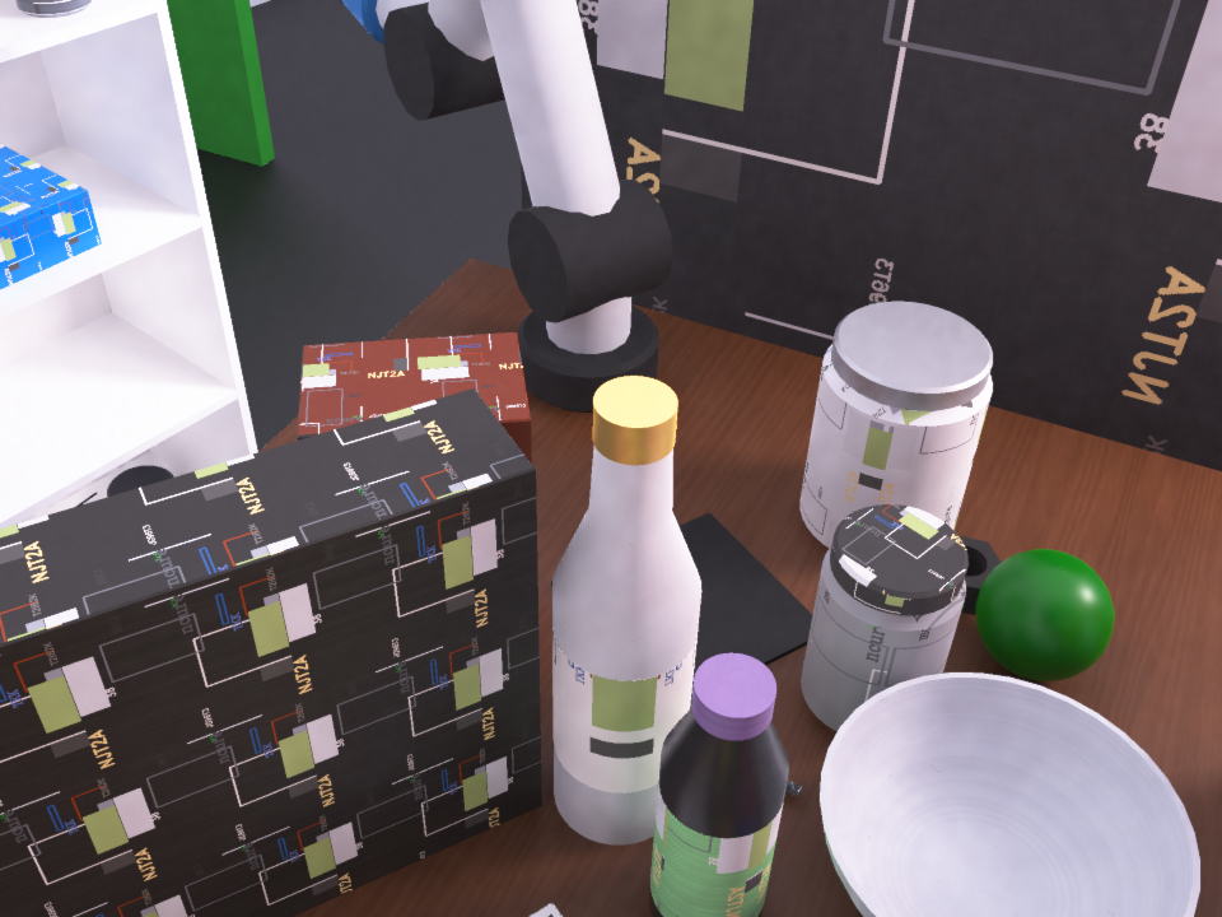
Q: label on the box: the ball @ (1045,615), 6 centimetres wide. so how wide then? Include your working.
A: True span ≈ 6.0 cm (given)
There's nothing to calculate: the width is 6.0 cm.
